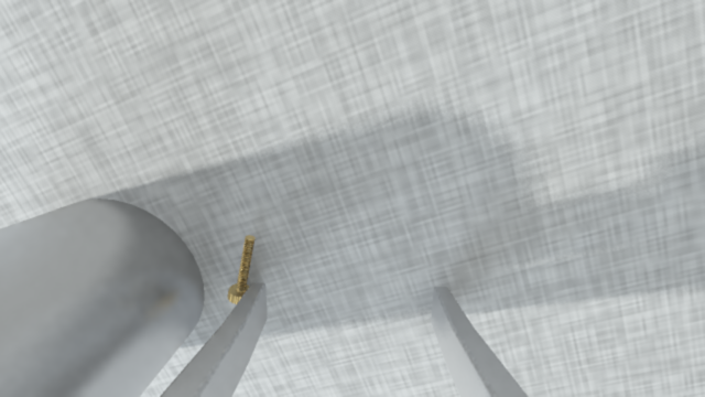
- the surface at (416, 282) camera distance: 137mm.
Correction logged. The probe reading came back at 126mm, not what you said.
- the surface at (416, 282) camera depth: 126mm.
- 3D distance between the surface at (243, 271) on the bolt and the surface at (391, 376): 75mm.
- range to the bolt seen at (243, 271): 124mm.
